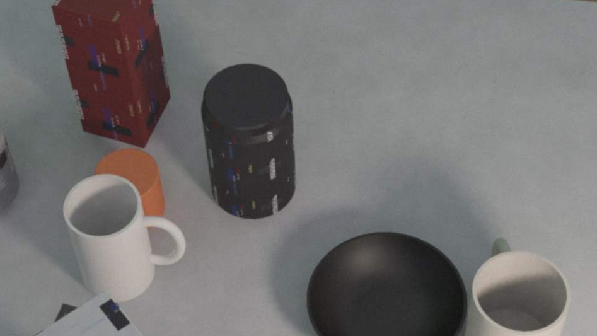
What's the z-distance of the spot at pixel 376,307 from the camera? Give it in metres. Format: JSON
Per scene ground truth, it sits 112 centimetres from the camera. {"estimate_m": 1.12}
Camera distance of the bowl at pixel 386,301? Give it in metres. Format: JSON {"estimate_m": 1.12}
